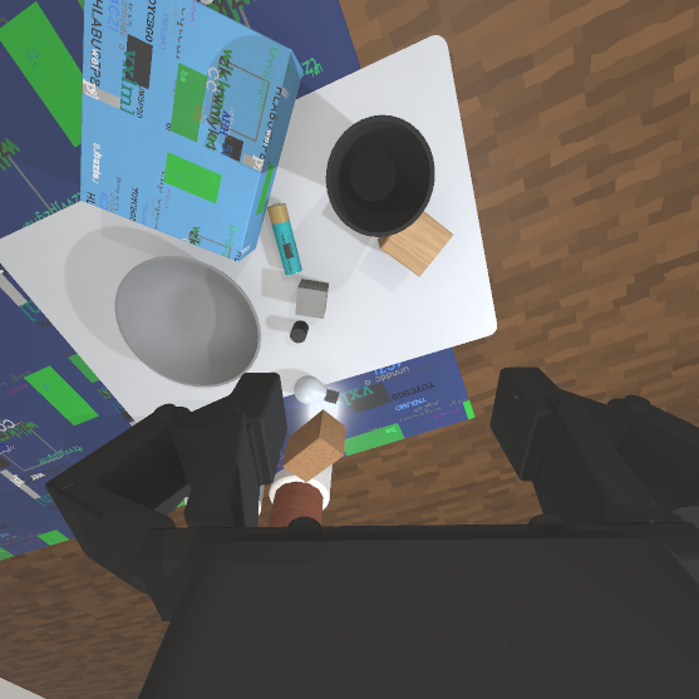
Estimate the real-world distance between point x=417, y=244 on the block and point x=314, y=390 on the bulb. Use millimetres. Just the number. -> 199
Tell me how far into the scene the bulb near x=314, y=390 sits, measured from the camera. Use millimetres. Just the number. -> 394
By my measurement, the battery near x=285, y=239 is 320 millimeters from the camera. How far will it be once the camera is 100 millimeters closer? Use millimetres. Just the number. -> 220
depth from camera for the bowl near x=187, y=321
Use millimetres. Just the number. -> 379
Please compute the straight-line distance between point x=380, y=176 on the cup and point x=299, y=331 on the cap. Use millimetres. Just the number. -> 171
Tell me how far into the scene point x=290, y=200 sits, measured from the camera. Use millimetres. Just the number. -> 320
